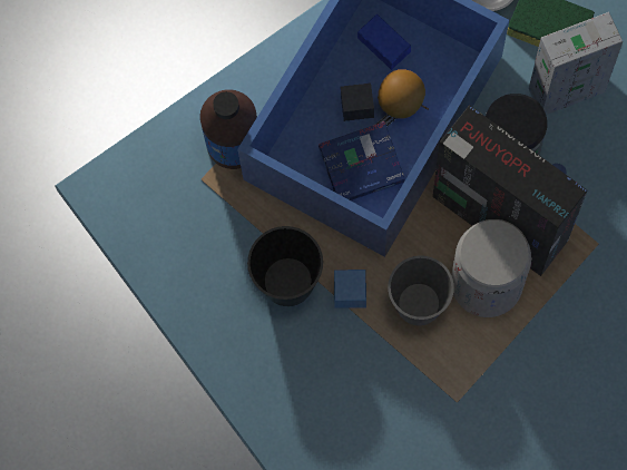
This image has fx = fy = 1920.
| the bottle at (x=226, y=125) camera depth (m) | 2.3 |
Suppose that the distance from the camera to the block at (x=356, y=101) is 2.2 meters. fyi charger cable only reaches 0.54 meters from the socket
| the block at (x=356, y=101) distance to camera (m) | 2.2 |
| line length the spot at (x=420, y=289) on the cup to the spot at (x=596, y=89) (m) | 0.3 |
